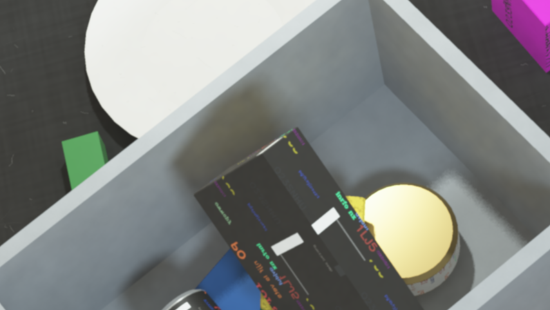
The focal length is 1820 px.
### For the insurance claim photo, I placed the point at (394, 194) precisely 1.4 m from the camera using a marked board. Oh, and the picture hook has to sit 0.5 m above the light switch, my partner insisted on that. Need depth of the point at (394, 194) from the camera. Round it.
1.4 m

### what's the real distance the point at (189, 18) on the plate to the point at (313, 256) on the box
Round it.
Approx. 0.4 m

